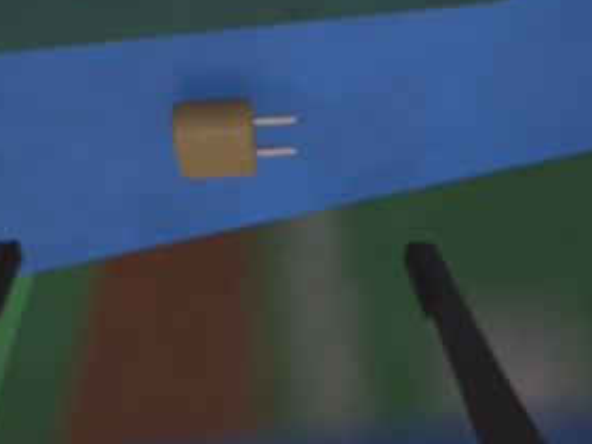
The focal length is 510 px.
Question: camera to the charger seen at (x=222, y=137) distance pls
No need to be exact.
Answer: 20 cm

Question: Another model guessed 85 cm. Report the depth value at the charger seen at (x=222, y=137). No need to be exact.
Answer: 20 cm

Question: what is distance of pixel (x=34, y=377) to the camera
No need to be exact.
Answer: 57 cm

